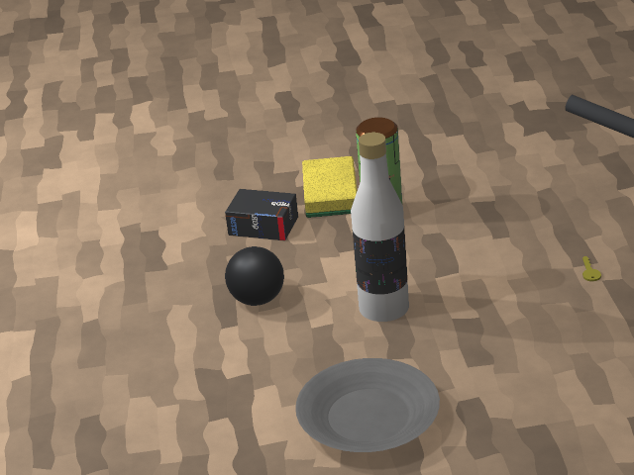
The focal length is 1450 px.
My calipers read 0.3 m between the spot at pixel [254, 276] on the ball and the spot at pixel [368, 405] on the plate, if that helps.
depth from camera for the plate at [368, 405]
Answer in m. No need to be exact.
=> ~2.1 m.
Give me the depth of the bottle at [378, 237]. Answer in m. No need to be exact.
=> ~2.1 m.
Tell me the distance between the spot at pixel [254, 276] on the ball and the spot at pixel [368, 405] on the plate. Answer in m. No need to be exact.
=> 0.3 m.
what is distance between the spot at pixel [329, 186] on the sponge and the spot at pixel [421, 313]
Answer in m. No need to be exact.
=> ~0.4 m.
